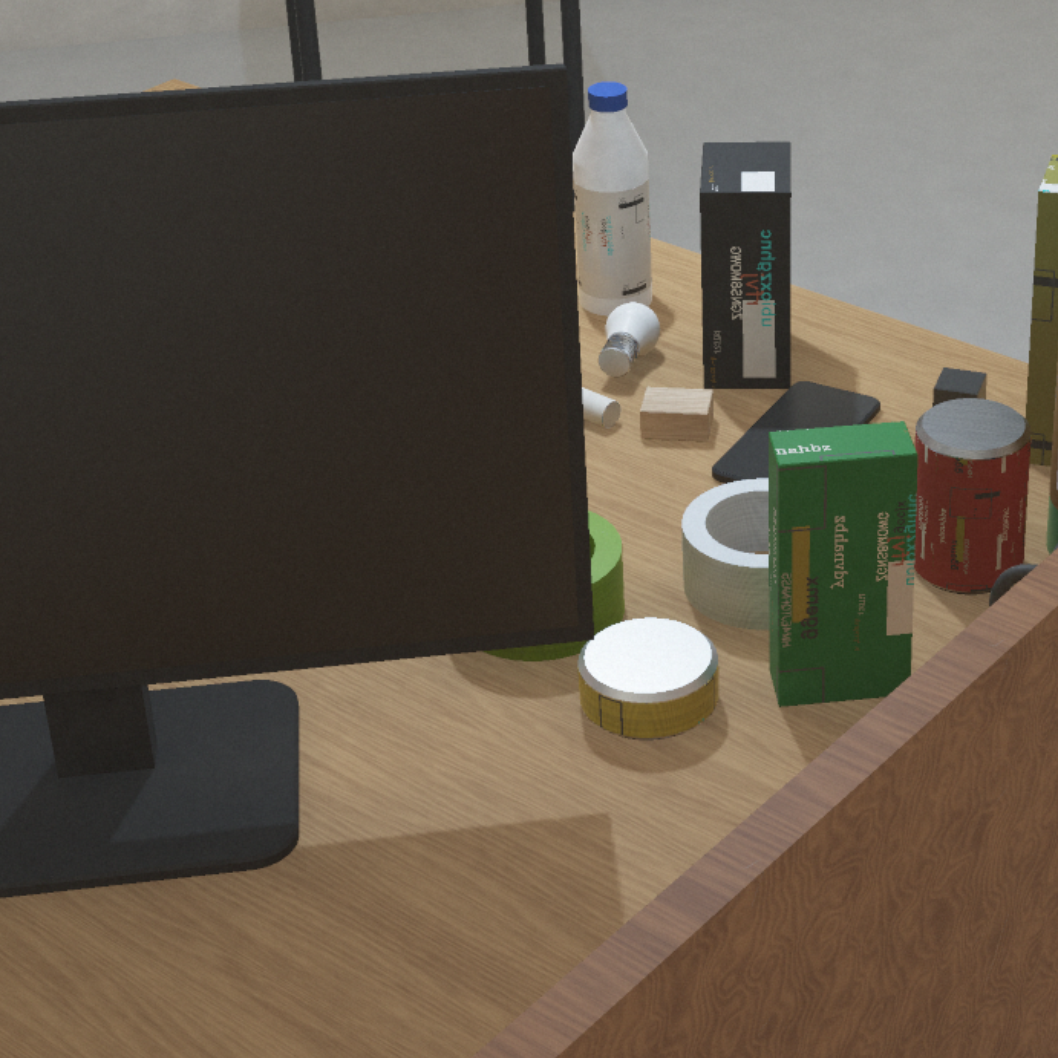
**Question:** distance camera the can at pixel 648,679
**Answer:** 1.44 m.

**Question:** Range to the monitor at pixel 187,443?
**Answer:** 1.29 m.

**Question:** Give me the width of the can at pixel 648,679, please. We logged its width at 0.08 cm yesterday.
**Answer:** That 0.08 cm doesn't fit this picture. I'd estimate 0.08 m.

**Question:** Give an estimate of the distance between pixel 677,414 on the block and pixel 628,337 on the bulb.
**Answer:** 0.11 m.

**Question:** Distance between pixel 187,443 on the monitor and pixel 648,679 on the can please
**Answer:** 0.32 m.

